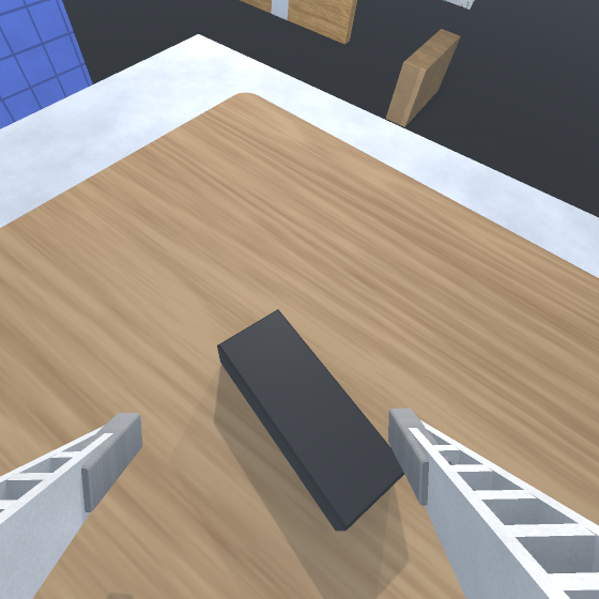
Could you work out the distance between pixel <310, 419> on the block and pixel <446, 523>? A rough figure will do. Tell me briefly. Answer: Somewhere around 3 inches.
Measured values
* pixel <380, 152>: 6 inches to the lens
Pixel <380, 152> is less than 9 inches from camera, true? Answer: yes
